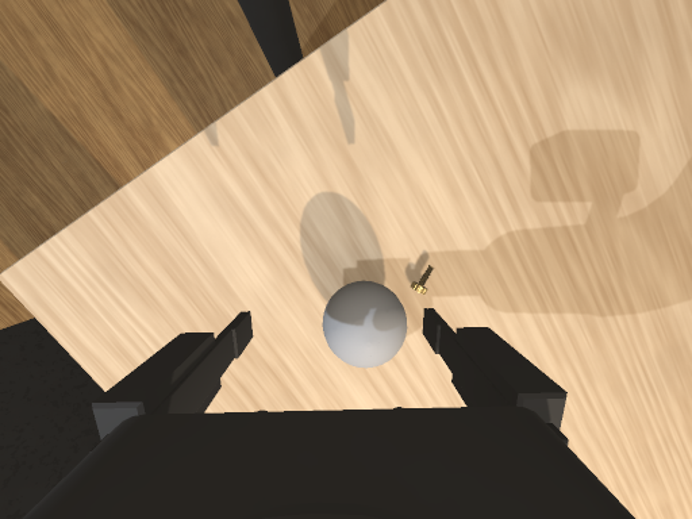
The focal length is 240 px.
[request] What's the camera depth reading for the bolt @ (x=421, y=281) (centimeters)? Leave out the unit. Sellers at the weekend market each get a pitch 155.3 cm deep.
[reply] 21.7
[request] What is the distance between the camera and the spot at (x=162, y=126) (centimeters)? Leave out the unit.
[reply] 78.5
